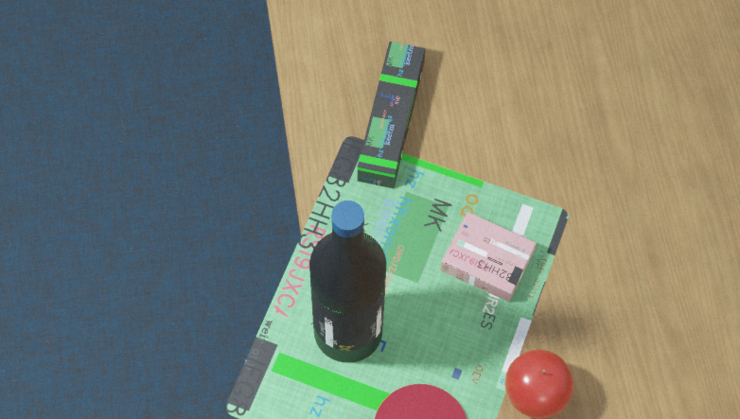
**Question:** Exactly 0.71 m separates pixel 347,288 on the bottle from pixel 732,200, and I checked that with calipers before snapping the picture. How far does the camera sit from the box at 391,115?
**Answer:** 2.23 m

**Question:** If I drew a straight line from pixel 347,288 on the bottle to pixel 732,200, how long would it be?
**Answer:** 0.71 m

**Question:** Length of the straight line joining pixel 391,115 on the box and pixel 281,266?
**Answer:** 0.96 m

